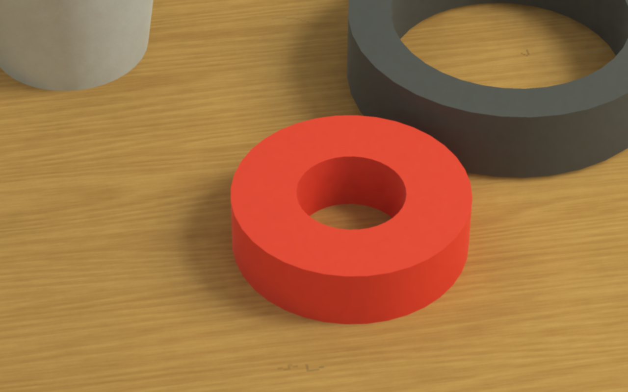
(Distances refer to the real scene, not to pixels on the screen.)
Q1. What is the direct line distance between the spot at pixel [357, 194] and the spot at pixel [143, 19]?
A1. 10 centimetres.

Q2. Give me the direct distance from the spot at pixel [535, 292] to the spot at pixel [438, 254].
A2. 3 centimetres.

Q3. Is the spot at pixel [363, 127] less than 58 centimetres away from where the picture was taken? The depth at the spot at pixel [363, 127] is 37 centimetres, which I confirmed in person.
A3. Yes.

